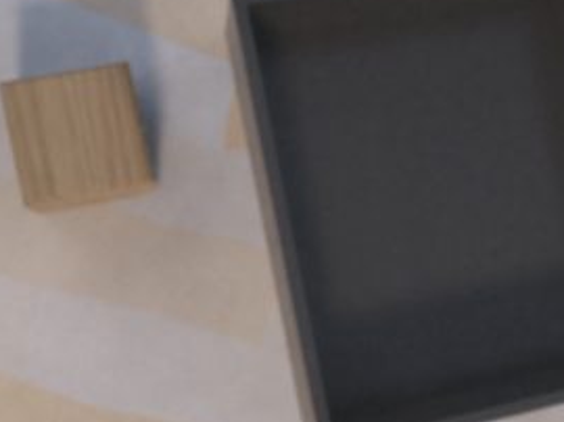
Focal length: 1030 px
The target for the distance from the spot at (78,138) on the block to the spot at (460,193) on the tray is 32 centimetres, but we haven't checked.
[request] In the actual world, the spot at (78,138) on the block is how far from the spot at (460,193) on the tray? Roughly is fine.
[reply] 10 centimetres
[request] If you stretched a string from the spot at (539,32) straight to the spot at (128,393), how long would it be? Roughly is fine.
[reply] 15 centimetres
